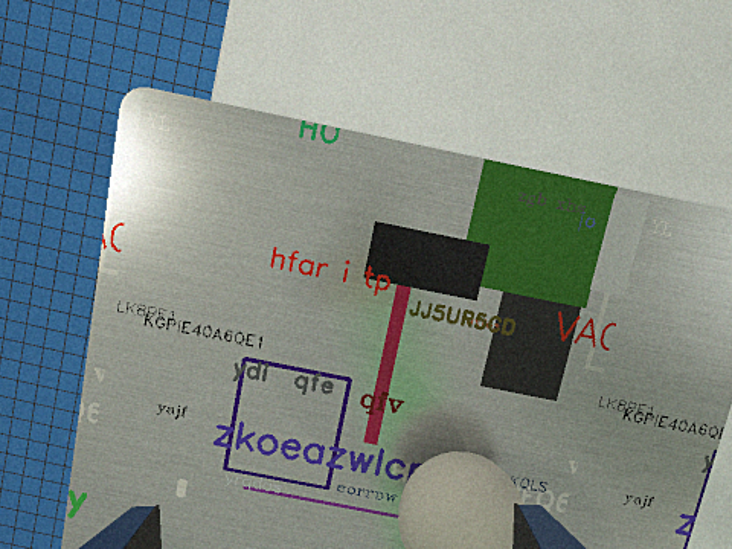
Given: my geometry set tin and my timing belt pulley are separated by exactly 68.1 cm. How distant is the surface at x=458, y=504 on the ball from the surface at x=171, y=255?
Around 19.9 cm.
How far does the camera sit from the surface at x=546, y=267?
Around 29 cm.
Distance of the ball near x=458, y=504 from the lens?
Around 24.9 cm.
